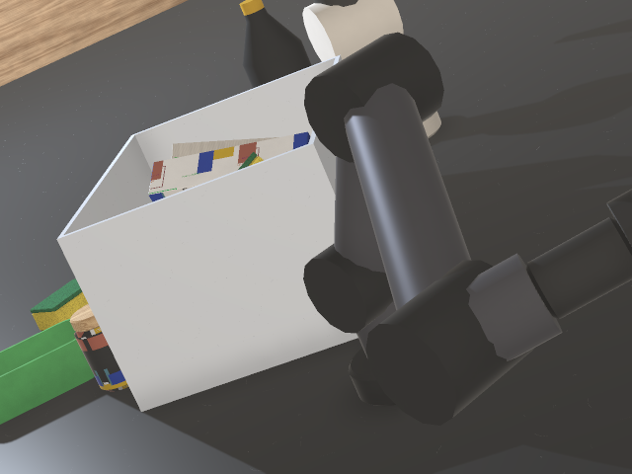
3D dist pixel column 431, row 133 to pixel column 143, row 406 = 0.8 metres
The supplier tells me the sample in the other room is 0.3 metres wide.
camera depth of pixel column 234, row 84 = 3.2 metres
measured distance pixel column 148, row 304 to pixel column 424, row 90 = 0.5 metres
